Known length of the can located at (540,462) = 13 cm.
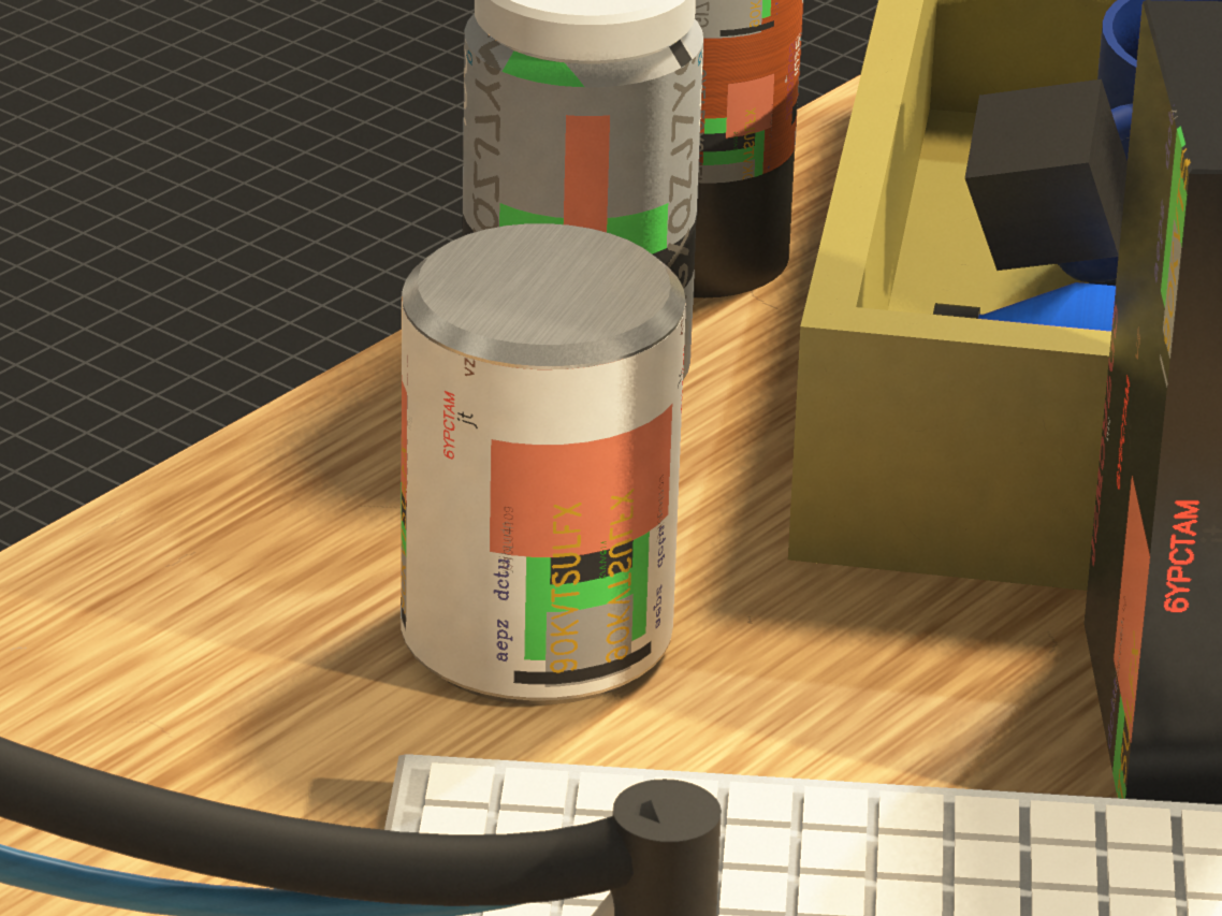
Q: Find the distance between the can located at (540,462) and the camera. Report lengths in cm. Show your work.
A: True size = 13.0 cm (your figure)
Edges: (541, 704), (544, 223)
Size in pixels = sqrt((544 - 541)^2 + (704 - 223)^2) = 481 px
Focal length ≈ 4570 px
Depth = focal length * true size / size in pixels = 4570 * 13.0 / 481 = 123.5 cm
